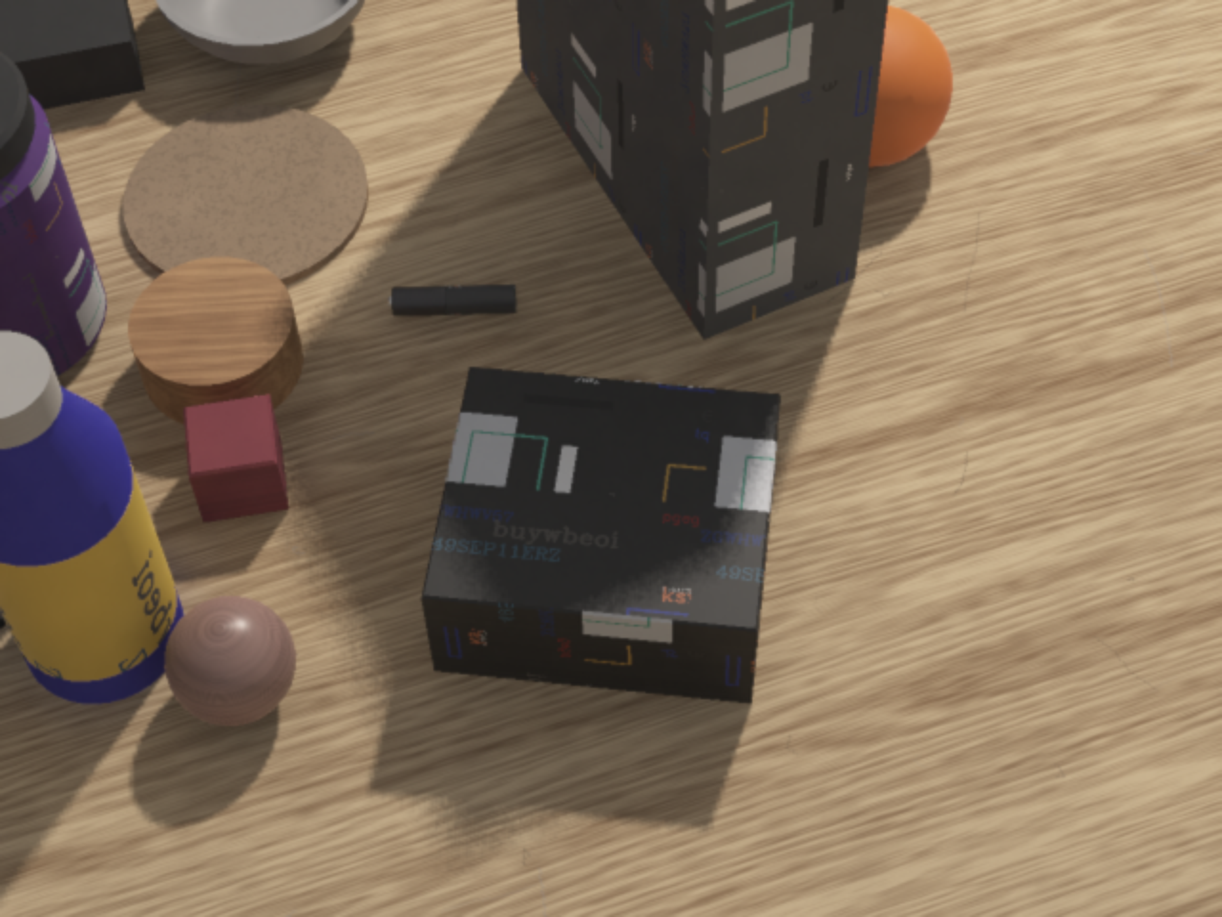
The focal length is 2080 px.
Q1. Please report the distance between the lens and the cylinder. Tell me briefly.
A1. Roughly 705 millimeters.

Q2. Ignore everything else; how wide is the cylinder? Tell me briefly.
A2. I'd say 56 millimeters.

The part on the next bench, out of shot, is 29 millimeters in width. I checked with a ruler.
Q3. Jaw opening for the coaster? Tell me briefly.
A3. Maybe 91 millimeters.

